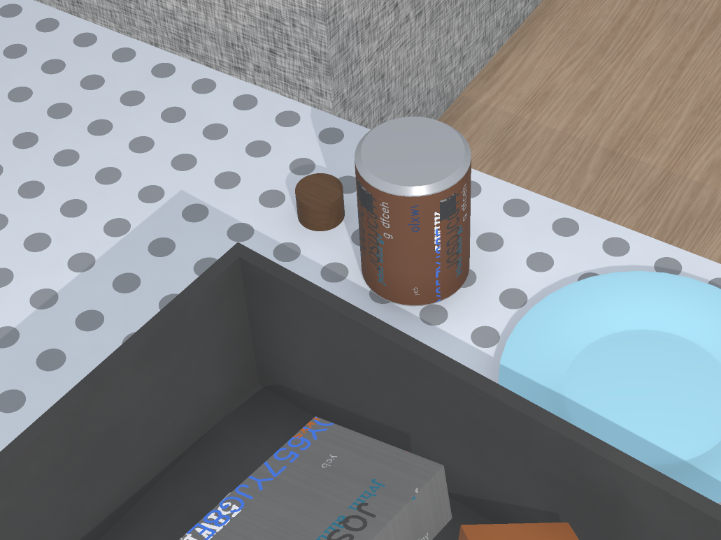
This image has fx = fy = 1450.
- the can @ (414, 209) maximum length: 12.6 cm.
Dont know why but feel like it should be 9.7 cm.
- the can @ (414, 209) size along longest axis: 12.6 cm.
